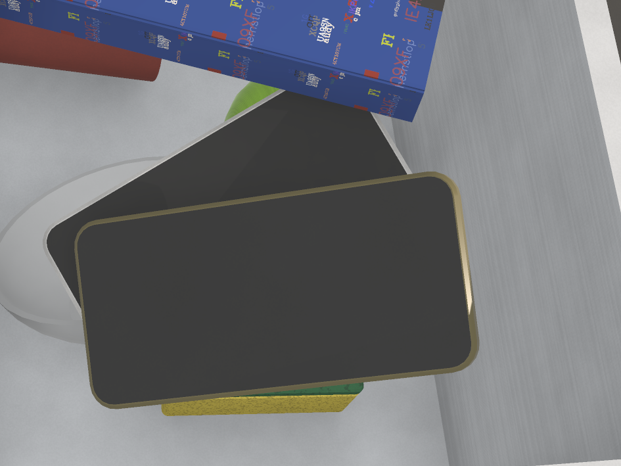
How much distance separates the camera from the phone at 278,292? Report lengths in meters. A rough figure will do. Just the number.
0.6
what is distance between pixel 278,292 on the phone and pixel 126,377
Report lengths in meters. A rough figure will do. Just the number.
0.07
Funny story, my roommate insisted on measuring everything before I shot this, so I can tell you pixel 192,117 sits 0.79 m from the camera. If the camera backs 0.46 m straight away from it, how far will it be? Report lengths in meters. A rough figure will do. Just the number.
1.25
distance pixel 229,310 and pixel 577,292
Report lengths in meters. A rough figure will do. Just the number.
0.14
